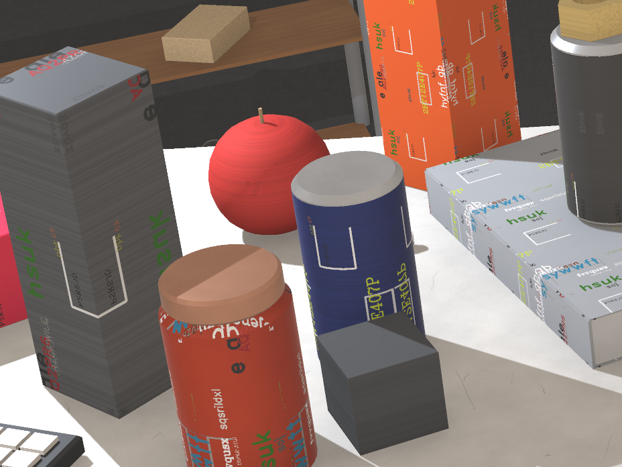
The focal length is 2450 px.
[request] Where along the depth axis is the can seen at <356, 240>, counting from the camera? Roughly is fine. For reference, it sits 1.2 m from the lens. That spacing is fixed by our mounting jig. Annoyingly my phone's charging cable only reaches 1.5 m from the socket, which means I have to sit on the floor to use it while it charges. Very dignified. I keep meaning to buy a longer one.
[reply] Depth: 1.2 m.
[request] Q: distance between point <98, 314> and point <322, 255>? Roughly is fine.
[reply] 0.1 m
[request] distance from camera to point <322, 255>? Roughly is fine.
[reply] That's 1.2 m.
